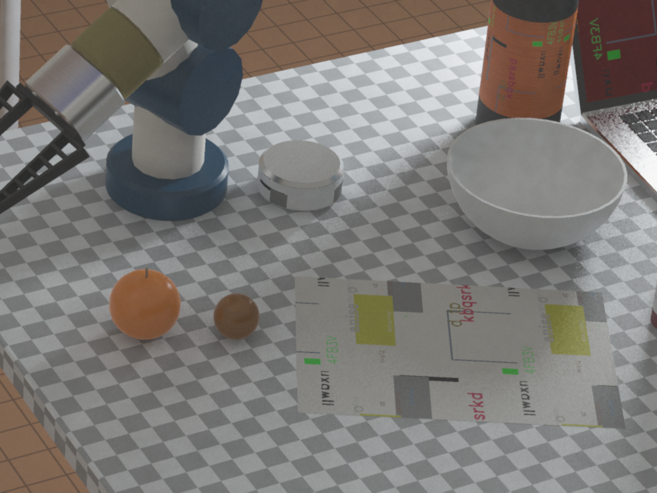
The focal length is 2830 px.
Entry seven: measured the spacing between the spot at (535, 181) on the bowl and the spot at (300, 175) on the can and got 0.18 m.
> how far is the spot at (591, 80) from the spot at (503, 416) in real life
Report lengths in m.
0.4
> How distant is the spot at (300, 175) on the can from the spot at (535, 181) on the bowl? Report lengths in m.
0.18
